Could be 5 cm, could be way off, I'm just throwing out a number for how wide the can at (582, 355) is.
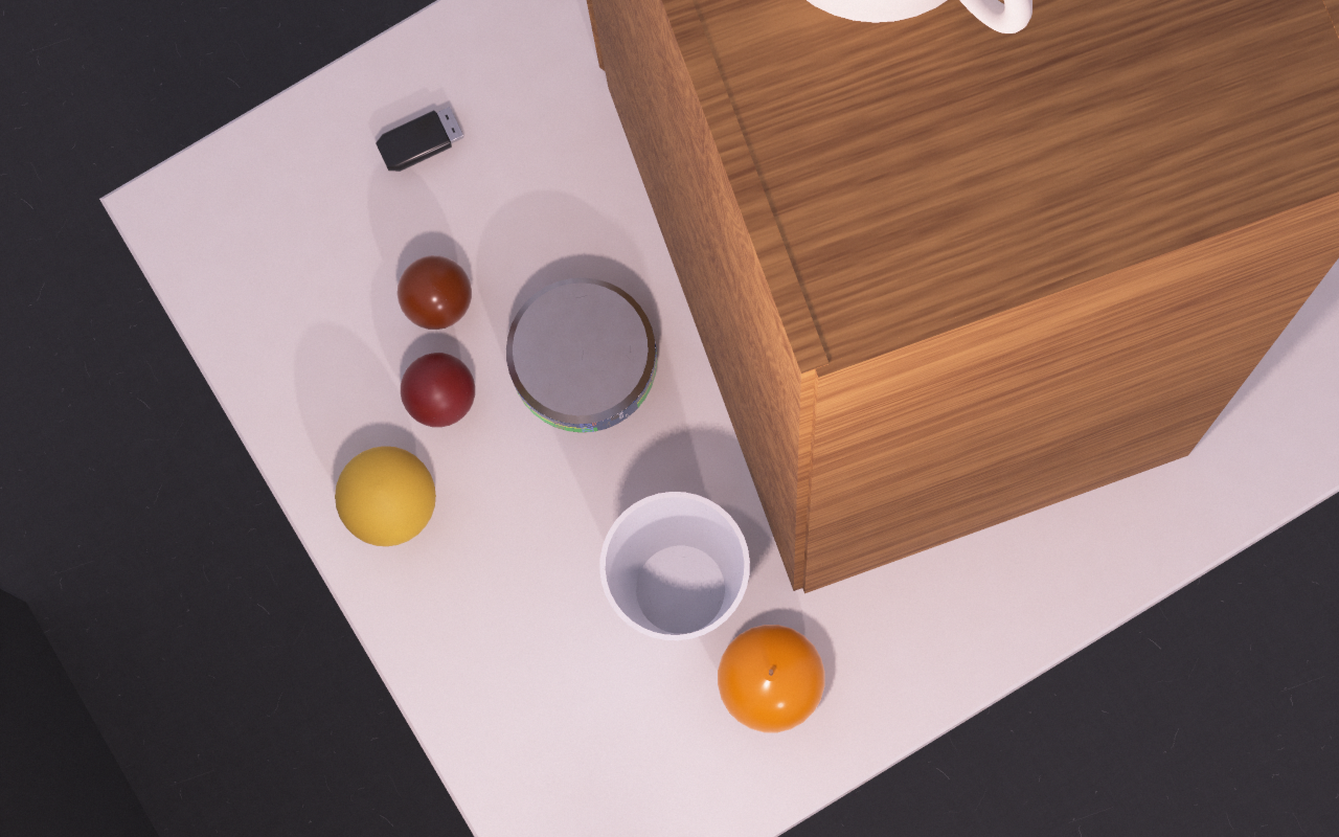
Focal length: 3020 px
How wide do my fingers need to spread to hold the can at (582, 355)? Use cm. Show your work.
Distance from the camera ≈ 171.3 cm
Opposite edges: (513, 384), (651, 325)
Apparent size = √((651 − 513)² + (384 − 325)²) = 150 px
Actual size = distance from the camera × apparent size / focal length = 171.3 × 150 / 3020 = 8.5 cm
